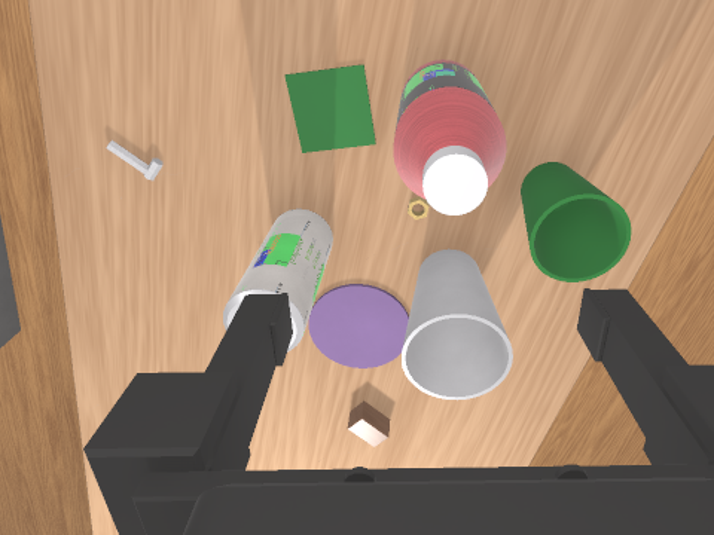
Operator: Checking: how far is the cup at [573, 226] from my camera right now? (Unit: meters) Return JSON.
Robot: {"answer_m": 0.379}
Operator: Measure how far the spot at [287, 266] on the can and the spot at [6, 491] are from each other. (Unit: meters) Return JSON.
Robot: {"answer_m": 2.442}
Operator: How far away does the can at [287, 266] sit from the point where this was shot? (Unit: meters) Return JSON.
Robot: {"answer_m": 0.35}
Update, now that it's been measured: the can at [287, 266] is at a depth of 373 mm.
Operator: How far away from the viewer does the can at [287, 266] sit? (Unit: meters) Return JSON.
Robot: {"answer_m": 0.373}
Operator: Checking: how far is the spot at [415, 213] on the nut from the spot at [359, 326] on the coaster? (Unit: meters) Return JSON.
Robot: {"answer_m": 0.138}
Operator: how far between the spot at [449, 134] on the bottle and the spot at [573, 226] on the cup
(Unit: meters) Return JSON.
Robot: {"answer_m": 0.198}
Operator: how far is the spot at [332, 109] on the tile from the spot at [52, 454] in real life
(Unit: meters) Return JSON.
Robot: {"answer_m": 2.288}
